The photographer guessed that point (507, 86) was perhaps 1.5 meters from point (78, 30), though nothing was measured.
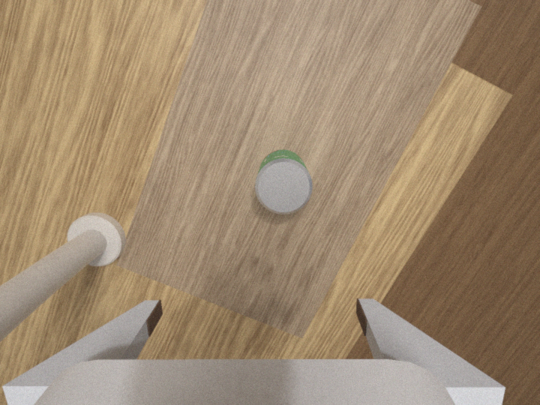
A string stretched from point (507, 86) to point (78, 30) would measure 1.493 meters.
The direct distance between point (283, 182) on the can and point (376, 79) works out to 0.221 meters.
